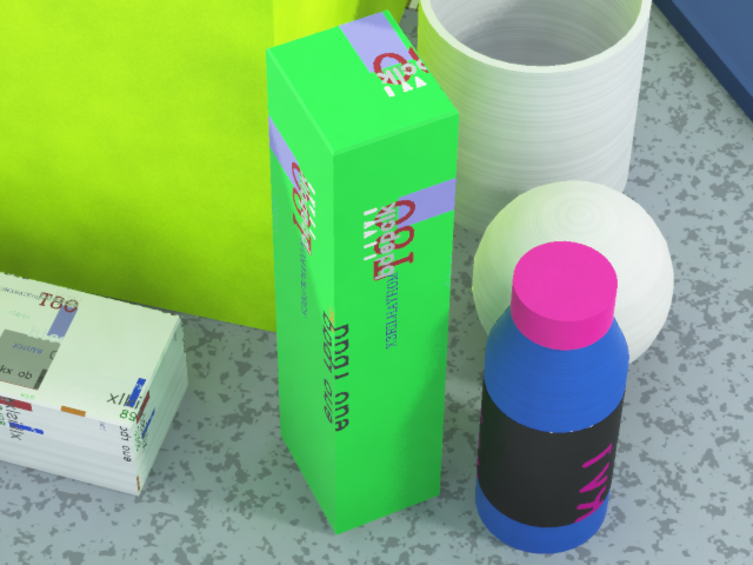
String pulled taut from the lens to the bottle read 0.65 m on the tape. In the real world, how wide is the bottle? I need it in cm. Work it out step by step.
Depth = 65.0 cm (as stated)
Edges: (482, 388), (621, 406)
Apparent span = √((621 − 482)² + (406 − 388)²) = 140 px
Focal length ≈ 2340 px
Real span = depth × apparent span ÷ focal length = 65.0 × 140 ÷ 2340 = 3.9 cm
